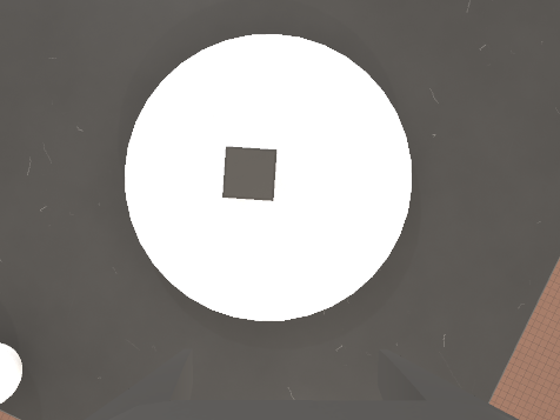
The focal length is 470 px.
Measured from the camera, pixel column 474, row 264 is 326 millimetres away.
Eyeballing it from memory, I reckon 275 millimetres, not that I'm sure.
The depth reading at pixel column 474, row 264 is 326 millimetres.
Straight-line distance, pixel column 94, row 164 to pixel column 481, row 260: 267 millimetres.
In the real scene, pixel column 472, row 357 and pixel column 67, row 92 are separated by 325 millimetres, point to point.
